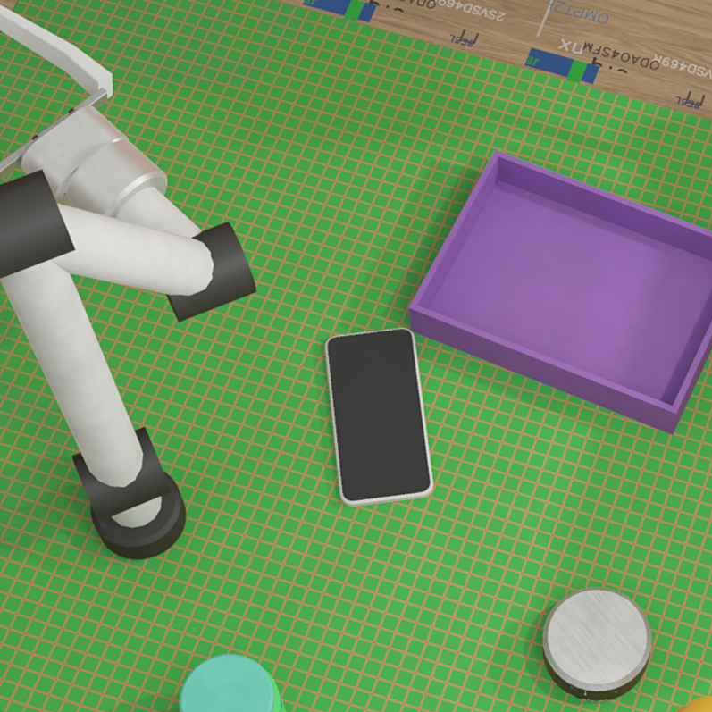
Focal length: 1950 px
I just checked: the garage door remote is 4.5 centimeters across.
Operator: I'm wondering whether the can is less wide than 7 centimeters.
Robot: no
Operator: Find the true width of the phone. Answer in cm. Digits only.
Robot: 8
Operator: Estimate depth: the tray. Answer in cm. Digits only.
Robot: 170
